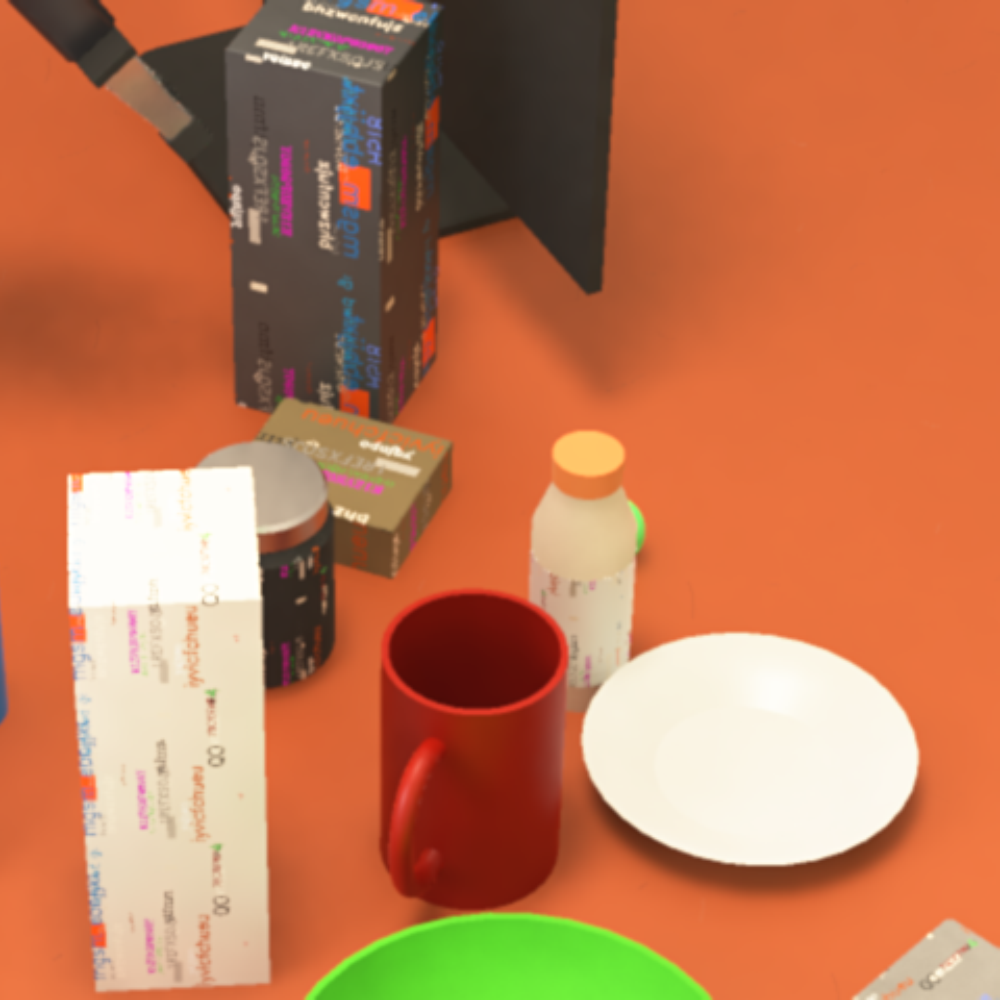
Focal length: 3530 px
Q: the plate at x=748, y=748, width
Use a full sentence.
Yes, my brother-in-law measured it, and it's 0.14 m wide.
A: Width-wise, the plate at x=748, y=748 comes in at 0.14 m.
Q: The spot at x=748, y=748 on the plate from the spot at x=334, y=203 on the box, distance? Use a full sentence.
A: In the real scene, the spot at x=748, y=748 on the plate and the spot at x=334, y=203 on the box are separated by 0.31 m, point to point.
